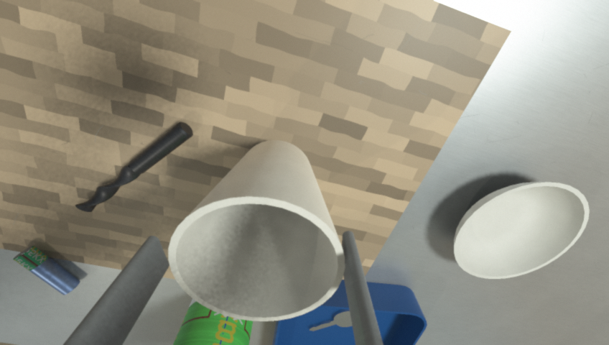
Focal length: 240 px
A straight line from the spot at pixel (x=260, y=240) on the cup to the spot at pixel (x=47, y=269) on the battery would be 204 millimeters long.
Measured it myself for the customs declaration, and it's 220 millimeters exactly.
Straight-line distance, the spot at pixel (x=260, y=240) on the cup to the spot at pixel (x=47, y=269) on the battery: 220 millimeters.
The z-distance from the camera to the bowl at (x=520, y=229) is 219 millimeters.
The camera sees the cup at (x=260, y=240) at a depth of 166 millimeters.
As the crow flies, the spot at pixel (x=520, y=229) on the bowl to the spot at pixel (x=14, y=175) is 427 millimeters.
